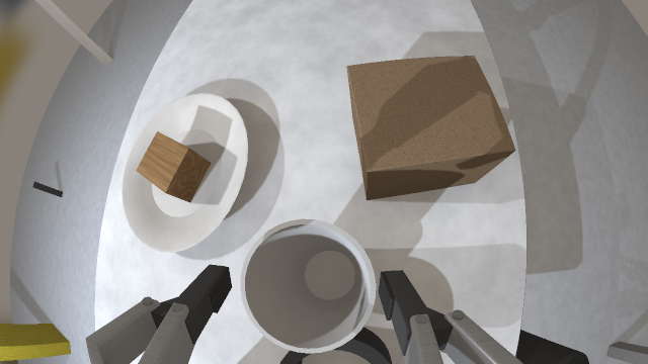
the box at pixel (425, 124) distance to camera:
17 cm
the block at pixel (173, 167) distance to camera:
23.9 cm
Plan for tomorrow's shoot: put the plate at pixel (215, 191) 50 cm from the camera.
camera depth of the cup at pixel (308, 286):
23 cm
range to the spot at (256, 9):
37.2 cm
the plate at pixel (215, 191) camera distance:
27.2 cm
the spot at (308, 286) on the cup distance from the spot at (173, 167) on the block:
18.3 cm
